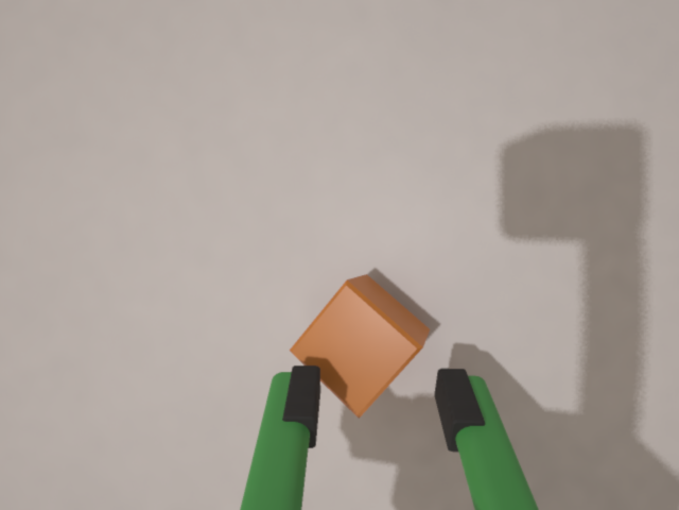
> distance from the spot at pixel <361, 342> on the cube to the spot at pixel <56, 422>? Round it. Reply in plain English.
~0.18 m
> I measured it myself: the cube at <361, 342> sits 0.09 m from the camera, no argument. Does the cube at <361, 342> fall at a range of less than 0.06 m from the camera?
No.
